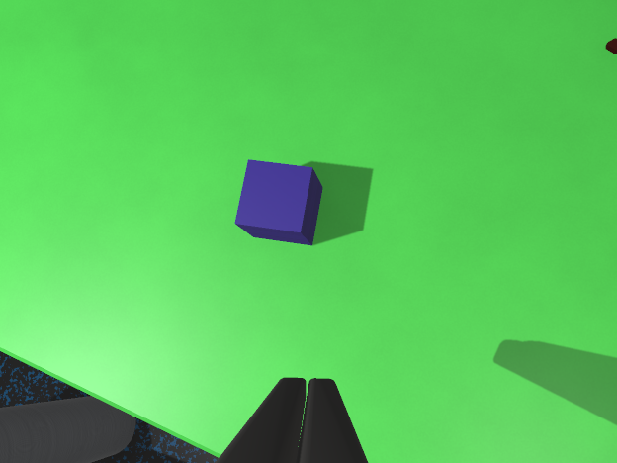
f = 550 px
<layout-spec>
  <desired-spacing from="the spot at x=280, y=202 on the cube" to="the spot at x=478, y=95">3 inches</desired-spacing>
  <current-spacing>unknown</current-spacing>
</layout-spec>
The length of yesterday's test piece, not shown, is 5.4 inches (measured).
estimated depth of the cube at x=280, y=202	8 inches
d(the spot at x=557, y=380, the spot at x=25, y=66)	11 inches
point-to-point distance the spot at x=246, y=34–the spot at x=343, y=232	4 inches
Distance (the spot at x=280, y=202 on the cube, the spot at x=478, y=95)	4 inches
